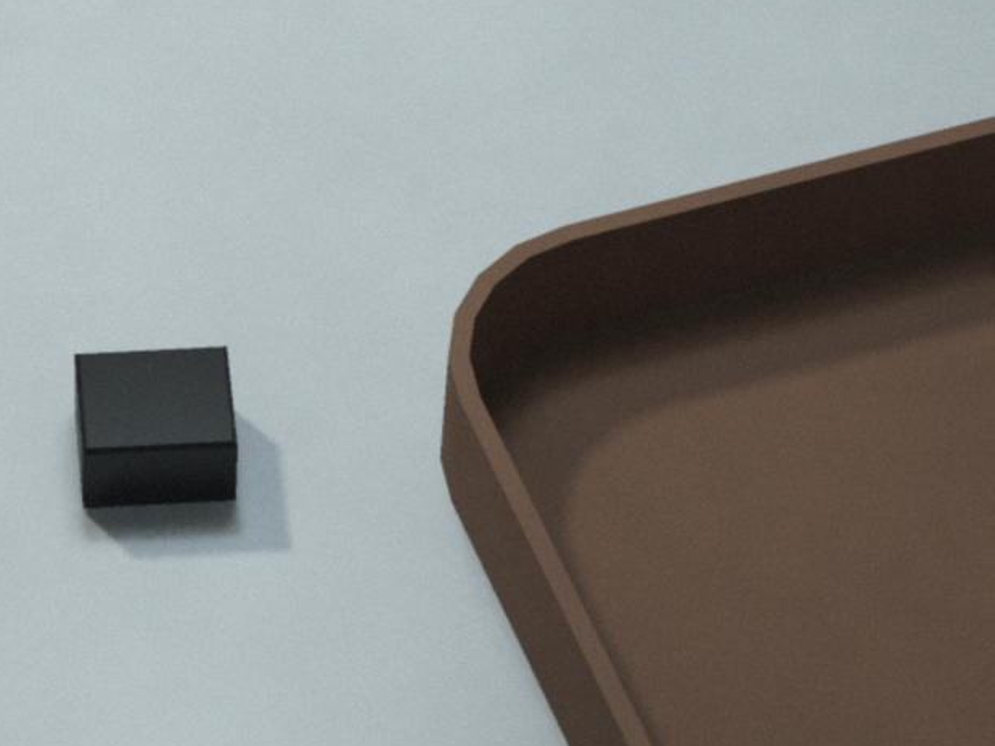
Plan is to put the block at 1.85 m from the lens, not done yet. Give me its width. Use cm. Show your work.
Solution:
Depth ~ 151.3 cm
Opposite edges: (77, 431), (233, 423)
Size in the image = sqrt((233 - 77)**2 + (431 - 423)**2) = 156 px
Focal length ~ 5450 px
Actual size = depth * size in the image / focal length = 151.3 * 156 / 5450 = 4.3 cm
